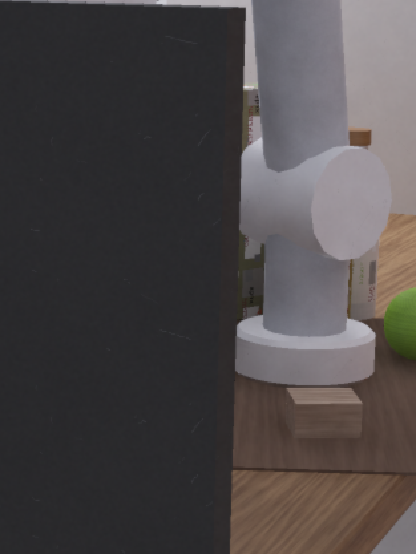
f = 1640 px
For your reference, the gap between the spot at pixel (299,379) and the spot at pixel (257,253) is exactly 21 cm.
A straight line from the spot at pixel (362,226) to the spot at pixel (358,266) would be 19 cm long.
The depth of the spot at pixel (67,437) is 58 cm.
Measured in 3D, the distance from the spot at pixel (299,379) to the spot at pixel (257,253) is 21 cm.
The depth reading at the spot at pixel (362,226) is 103 cm.
